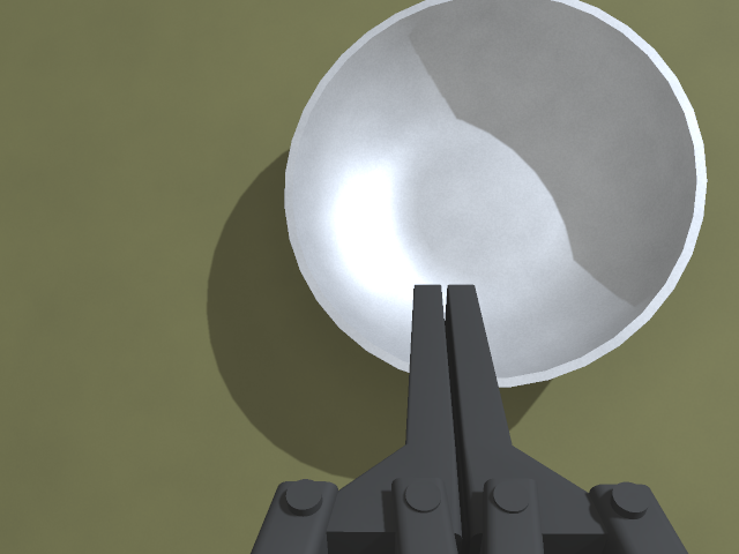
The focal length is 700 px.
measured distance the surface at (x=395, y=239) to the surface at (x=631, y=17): 12.8 centimeters
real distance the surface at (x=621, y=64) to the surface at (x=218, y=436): 20.5 centimeters
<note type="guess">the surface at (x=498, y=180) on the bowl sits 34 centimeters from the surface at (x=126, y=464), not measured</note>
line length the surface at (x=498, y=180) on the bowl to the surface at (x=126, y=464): 18.6 centimeters
